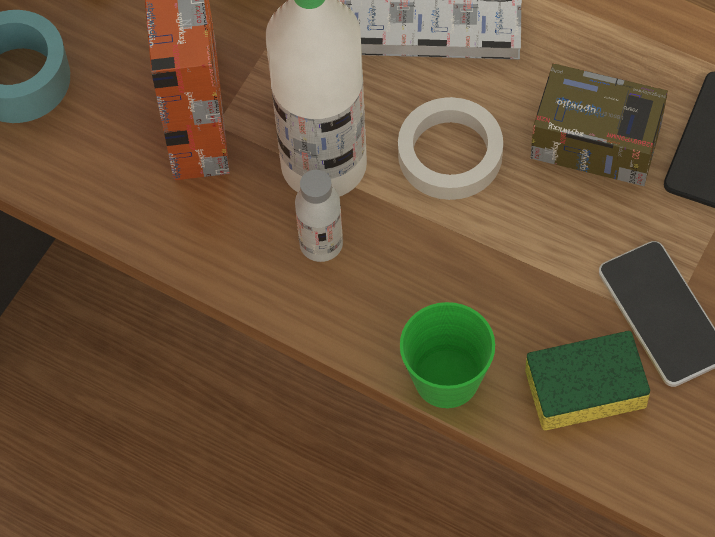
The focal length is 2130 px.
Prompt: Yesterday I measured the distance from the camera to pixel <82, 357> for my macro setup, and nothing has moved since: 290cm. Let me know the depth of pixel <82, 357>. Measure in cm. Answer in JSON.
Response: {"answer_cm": 290}

